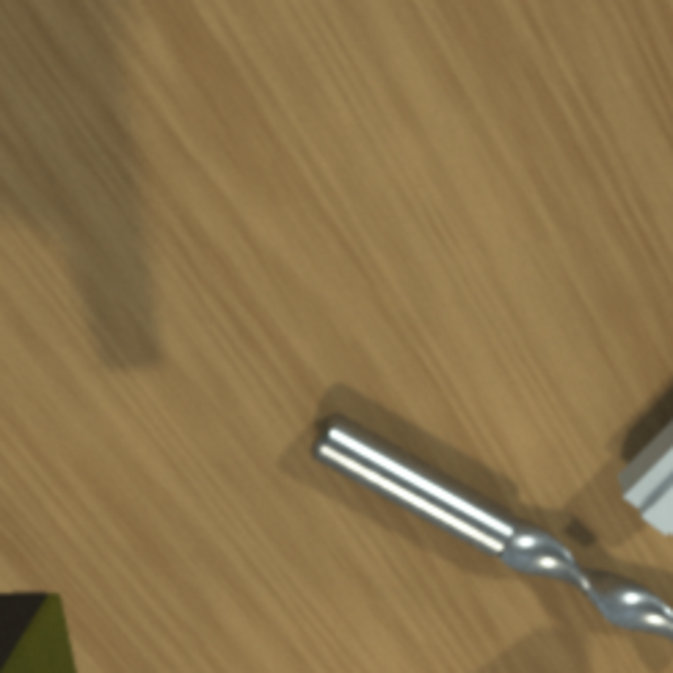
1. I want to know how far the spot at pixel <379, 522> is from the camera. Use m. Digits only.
0.181
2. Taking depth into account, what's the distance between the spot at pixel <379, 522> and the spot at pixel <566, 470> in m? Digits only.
0.03
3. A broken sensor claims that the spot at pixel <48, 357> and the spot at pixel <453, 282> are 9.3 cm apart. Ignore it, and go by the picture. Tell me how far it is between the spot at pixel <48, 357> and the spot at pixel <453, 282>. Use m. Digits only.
0.06
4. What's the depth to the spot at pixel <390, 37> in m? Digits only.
0.154
